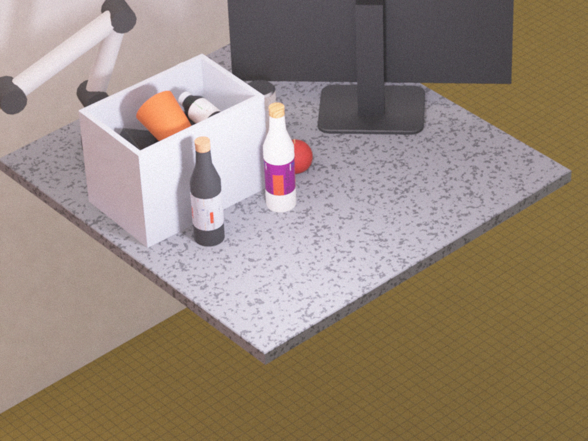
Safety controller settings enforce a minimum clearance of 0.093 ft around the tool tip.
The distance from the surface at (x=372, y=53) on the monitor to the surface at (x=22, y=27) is 2.6 ft.
